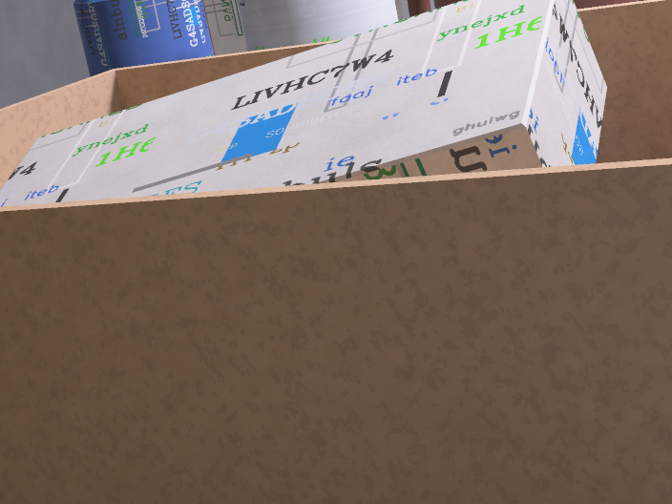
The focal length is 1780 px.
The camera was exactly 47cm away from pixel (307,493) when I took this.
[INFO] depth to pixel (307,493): 47cm
